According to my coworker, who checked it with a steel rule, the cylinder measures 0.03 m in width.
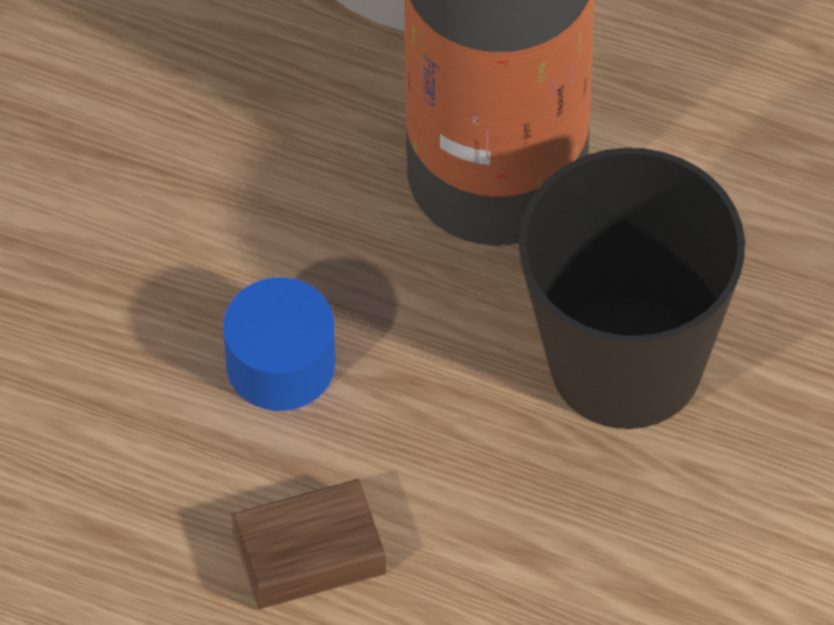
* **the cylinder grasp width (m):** 0.03
